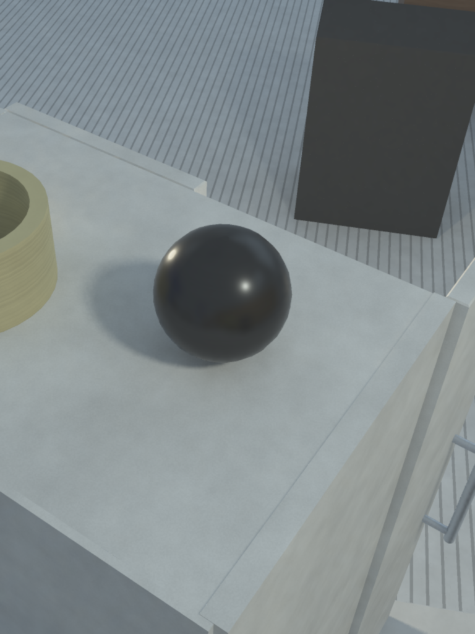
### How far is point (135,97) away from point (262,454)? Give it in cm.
307.2 centimeters

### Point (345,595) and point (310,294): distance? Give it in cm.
25.5 centimeters

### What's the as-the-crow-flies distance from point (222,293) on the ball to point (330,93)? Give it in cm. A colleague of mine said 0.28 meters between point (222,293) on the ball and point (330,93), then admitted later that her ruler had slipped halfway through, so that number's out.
212.4 centimeters

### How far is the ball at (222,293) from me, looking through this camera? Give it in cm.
34.7 centimeters

